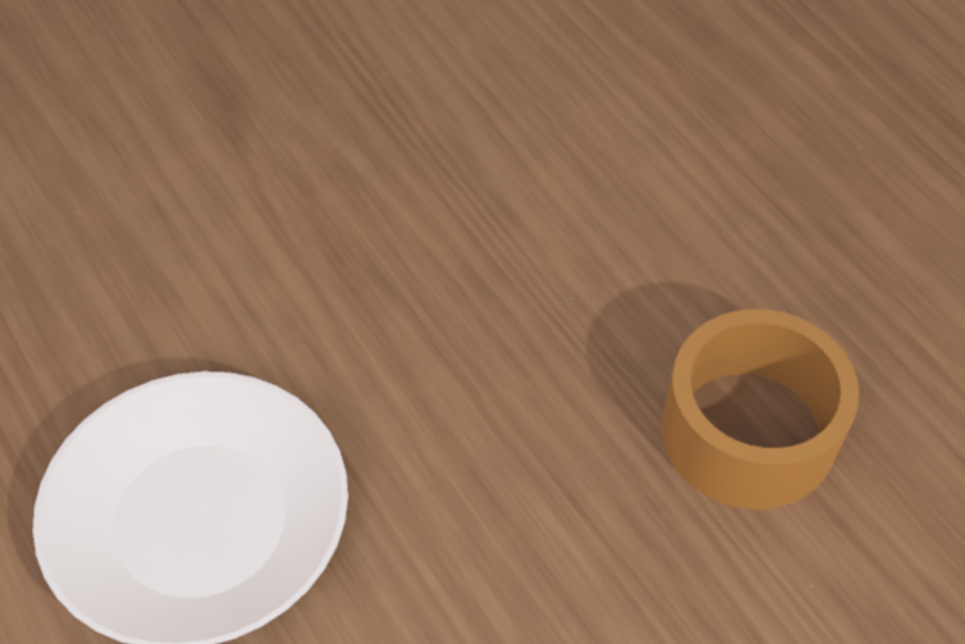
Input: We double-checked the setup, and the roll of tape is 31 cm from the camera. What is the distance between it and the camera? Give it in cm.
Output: 31 cm
